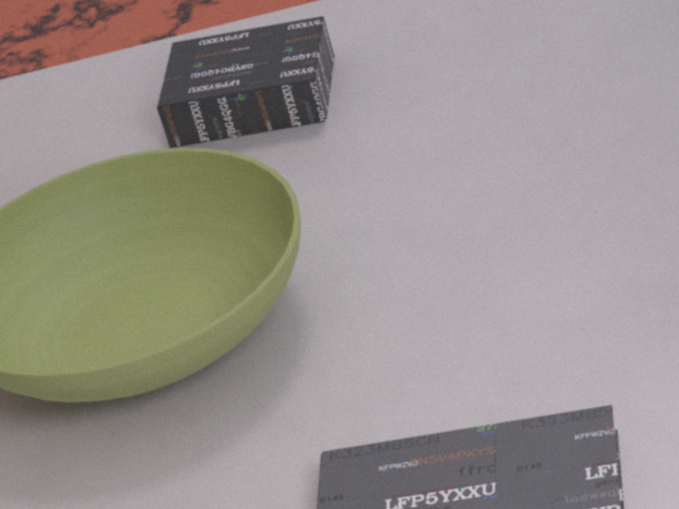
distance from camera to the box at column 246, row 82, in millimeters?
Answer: 1292 mm.
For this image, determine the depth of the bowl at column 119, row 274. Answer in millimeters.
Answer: 1208 mm.
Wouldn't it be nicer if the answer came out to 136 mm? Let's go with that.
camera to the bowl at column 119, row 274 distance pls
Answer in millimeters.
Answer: 1208 mm.
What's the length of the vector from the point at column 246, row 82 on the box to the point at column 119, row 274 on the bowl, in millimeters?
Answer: 146 mm.
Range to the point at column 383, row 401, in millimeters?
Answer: 1079 mm.
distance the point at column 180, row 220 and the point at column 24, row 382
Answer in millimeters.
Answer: 162 mm.
